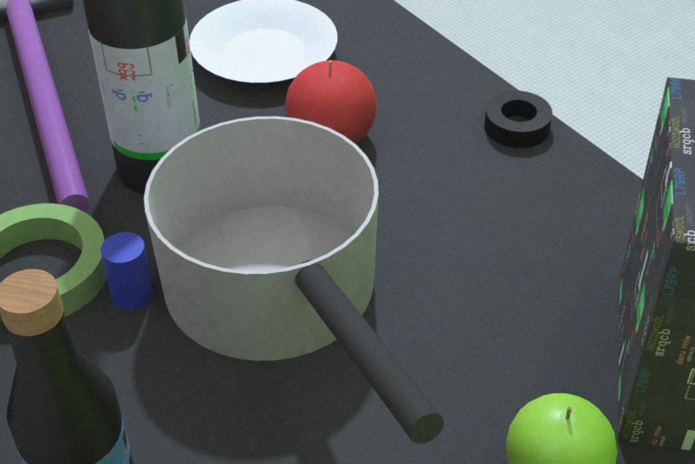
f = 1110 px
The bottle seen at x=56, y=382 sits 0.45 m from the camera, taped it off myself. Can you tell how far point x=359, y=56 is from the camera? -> 0.843 m
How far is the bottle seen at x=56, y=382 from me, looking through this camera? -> 0.45 m
